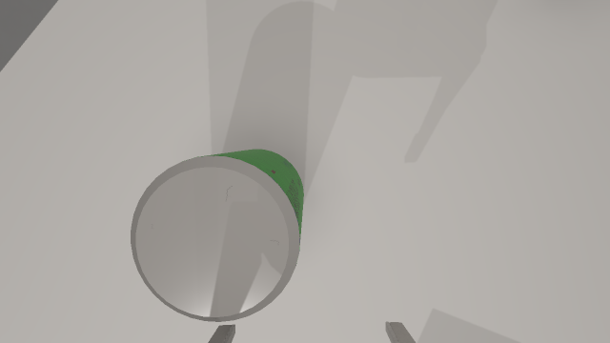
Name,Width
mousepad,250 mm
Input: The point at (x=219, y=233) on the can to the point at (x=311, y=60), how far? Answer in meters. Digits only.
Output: 0.156
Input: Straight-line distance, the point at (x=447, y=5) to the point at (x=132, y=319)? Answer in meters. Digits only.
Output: 0.322
